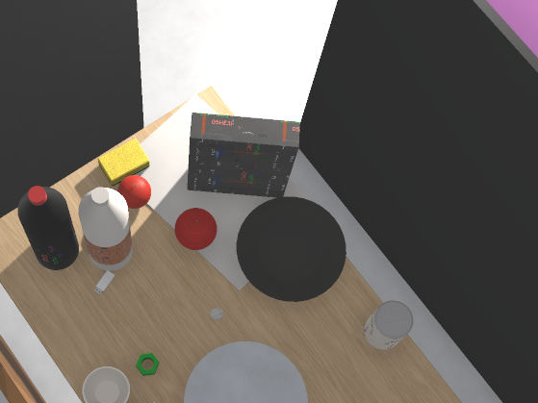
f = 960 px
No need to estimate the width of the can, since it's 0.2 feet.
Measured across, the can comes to 0.2 feet.
